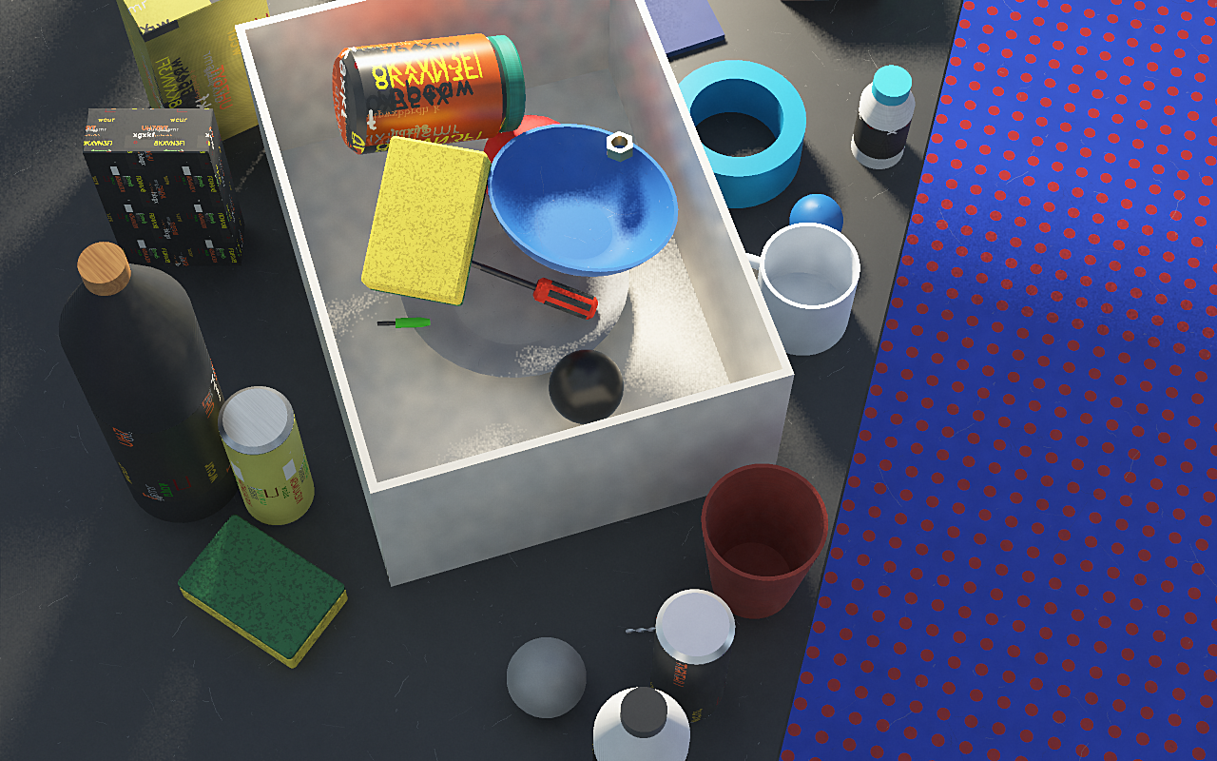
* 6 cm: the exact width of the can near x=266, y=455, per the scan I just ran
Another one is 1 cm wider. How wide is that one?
7 cm.

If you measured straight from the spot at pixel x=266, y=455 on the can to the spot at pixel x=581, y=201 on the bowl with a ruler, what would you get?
About 38 cm.

